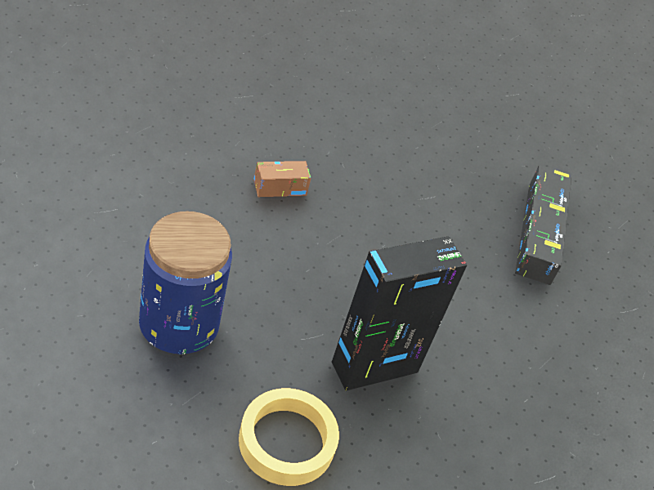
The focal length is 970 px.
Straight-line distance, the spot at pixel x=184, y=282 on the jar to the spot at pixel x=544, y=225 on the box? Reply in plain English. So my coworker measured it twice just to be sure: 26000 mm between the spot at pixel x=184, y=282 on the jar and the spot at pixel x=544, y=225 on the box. That 26000 mm doesn't fit this picture. I'd estimate 511 mm.
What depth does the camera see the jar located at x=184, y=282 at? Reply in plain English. Looks like 964 mm.
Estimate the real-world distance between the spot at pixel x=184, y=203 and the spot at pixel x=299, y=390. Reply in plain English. I get 312 mm.
